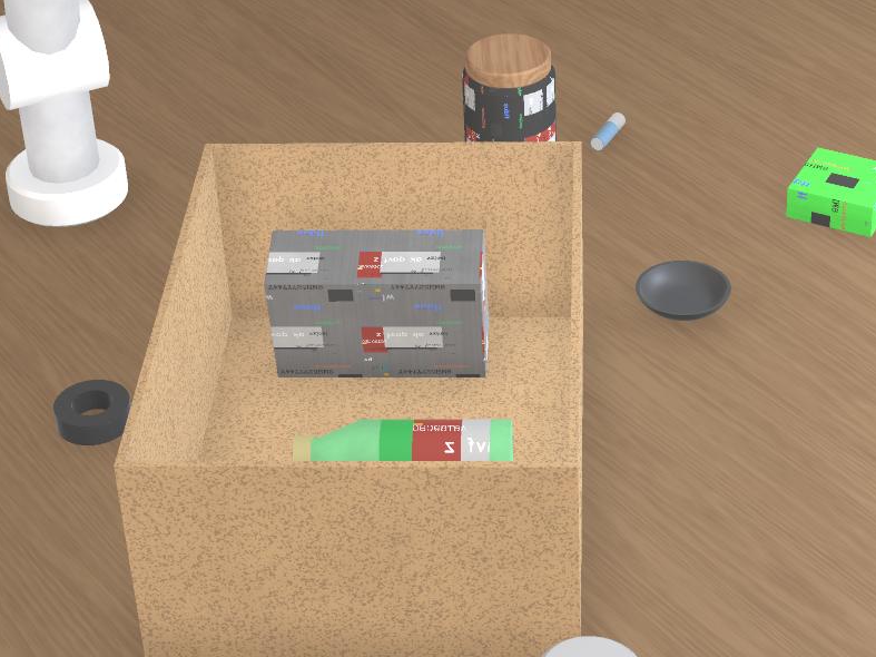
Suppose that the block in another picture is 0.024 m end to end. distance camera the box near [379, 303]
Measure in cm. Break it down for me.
True size ≈ 17.1 cm
Edge pixels: (267, 303), (486, 303)
Size in the image = 486 - 267 = 219 px
Focal length ≈ 2190 px
Depth = focal length × true size / size in the image = 2190 × 17.1 / 219 = 171.0 cm
